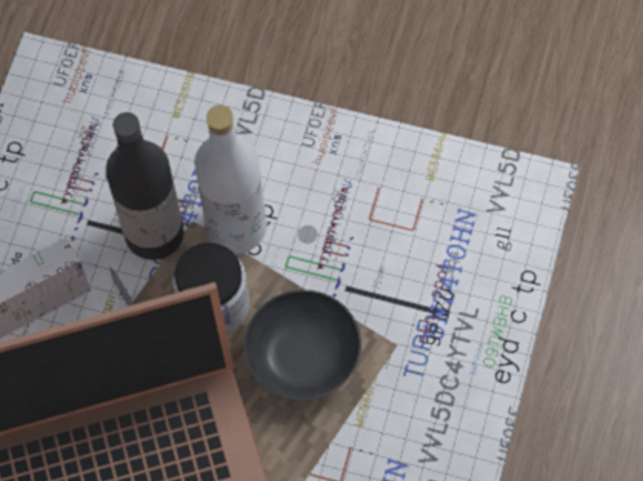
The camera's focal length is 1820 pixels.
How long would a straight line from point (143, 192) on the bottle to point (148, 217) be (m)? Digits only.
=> 0.06
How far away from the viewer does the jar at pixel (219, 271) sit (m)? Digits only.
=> 2.16
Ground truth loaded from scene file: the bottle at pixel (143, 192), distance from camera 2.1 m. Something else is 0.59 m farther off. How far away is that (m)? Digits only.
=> 2.69
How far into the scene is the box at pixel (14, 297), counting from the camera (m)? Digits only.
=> 2.16
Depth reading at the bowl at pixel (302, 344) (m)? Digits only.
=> 2.22
